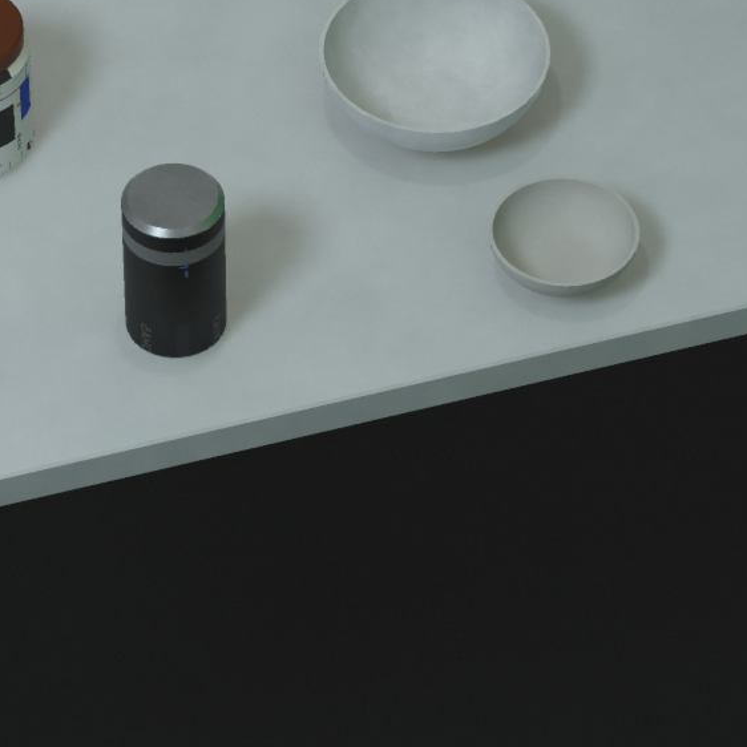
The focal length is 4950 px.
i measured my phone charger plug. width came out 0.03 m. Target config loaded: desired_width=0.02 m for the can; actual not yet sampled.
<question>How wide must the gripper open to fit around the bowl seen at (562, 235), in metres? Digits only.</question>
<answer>0.1</answer>
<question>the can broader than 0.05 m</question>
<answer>yes</answer>
